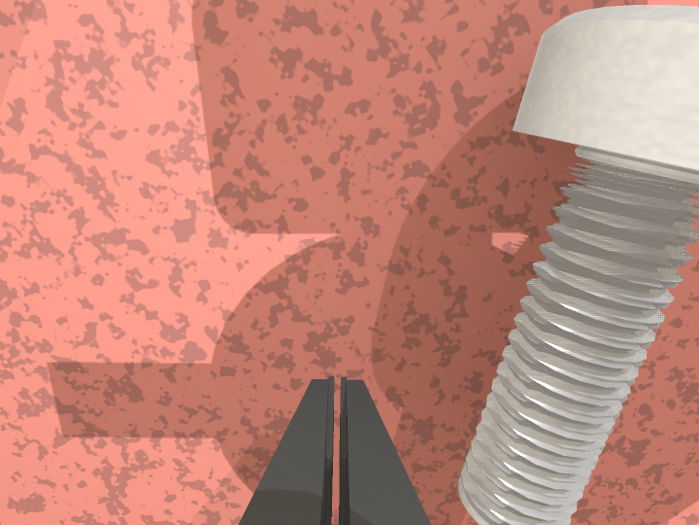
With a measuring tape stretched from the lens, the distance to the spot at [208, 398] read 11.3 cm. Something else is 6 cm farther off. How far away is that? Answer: 17.3 cm
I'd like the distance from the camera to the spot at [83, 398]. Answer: 11.2 cm
